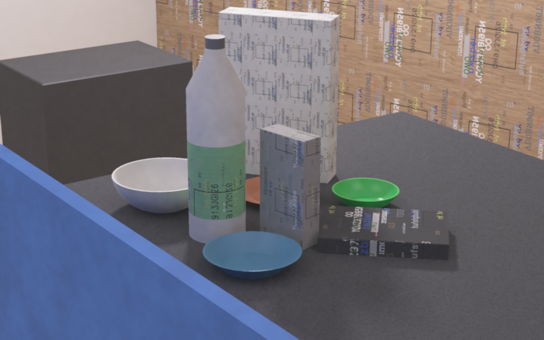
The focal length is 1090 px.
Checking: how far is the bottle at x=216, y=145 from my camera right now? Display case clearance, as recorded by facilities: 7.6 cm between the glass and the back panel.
about 160 cm
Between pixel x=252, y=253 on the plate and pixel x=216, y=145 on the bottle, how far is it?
about 17 cm
